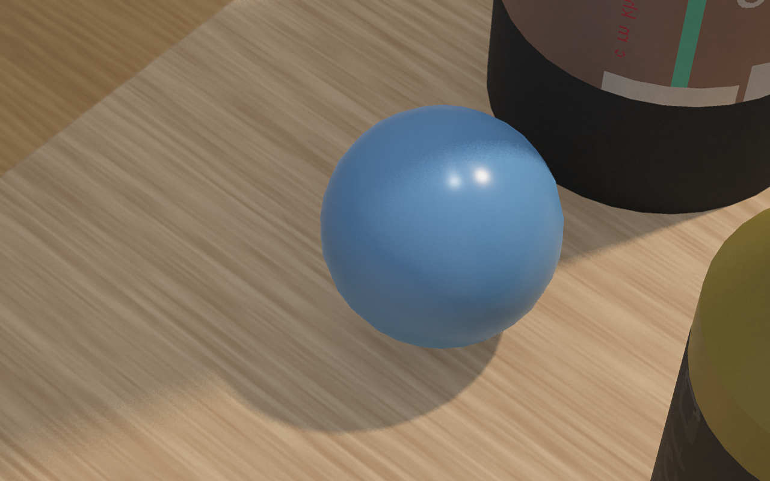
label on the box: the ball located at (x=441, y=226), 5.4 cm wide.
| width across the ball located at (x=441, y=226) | 5.4 cm |
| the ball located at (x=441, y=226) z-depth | 38.1 cm |
